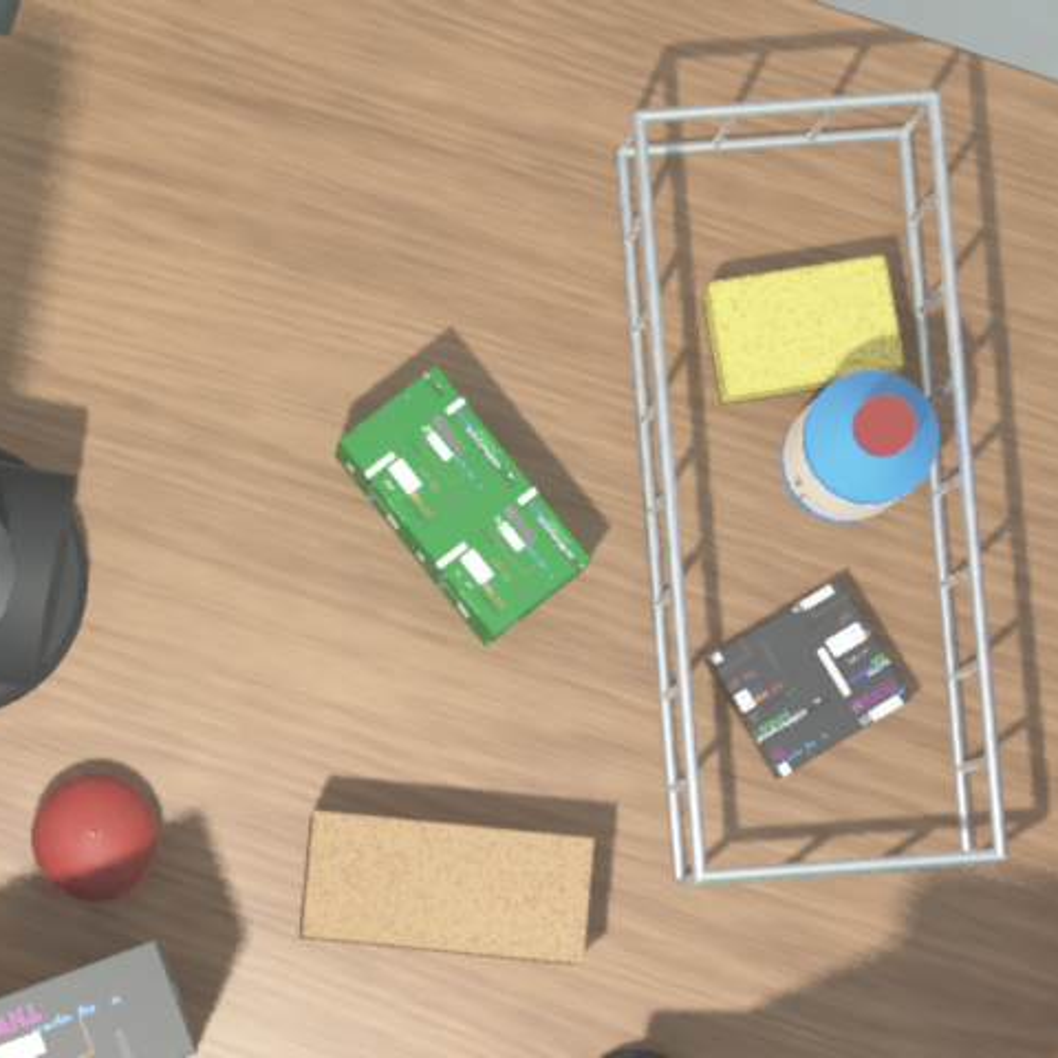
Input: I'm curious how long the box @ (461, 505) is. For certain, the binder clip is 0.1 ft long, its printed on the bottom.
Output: 0.4 ft.
